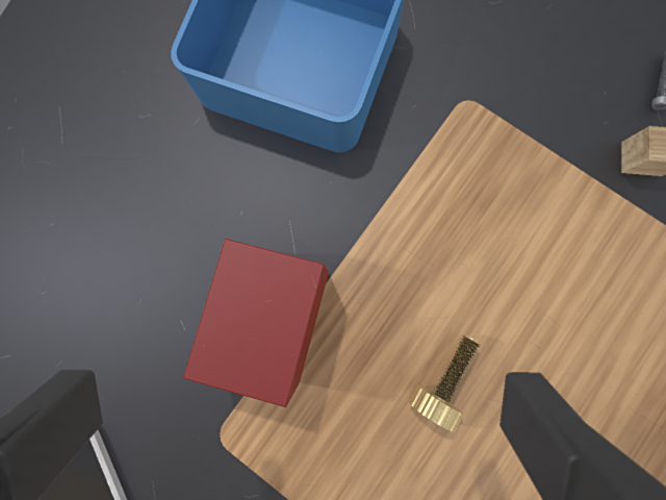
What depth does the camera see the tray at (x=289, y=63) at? 26.9 cm
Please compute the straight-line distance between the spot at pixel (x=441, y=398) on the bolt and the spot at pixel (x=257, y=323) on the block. 11.4 cm
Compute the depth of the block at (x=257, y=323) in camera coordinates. 19.2 cm
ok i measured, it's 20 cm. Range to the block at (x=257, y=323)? 20 cm
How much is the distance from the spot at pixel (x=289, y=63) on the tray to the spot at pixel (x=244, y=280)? 16.8 cm
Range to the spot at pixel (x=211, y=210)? 27.2 cm
